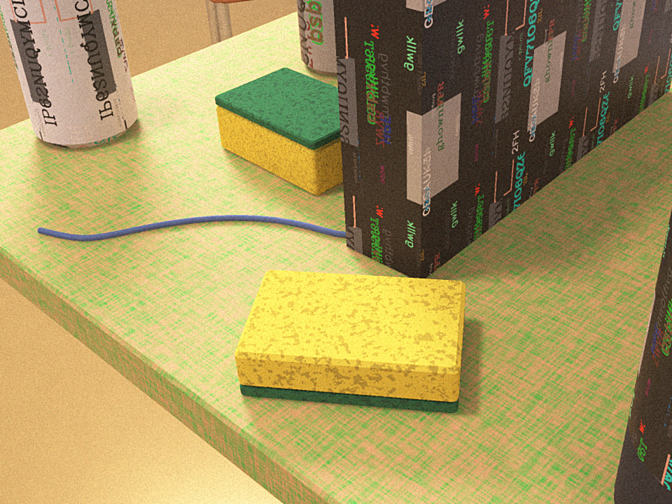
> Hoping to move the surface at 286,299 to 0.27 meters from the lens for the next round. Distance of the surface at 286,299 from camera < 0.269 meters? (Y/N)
N.
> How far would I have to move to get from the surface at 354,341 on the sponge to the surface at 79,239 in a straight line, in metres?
0.204
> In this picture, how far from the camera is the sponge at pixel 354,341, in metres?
0.378
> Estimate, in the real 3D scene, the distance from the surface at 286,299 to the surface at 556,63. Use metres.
0.205
